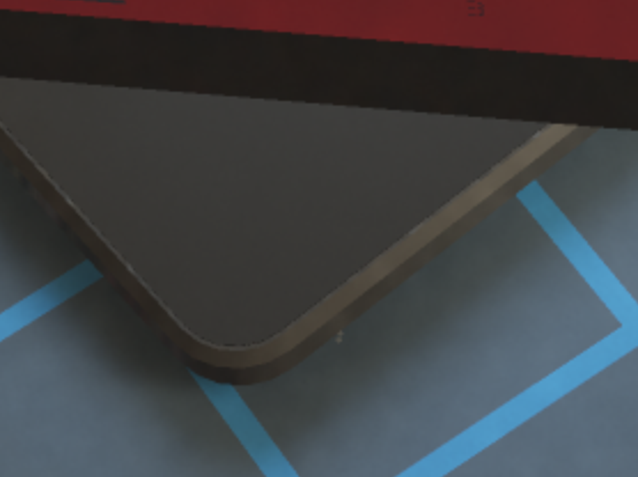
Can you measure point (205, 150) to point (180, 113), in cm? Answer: around 0.6 cm
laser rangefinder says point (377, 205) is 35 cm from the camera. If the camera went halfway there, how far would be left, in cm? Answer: 17.5 cm
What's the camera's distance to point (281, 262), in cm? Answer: around 34.7 cm
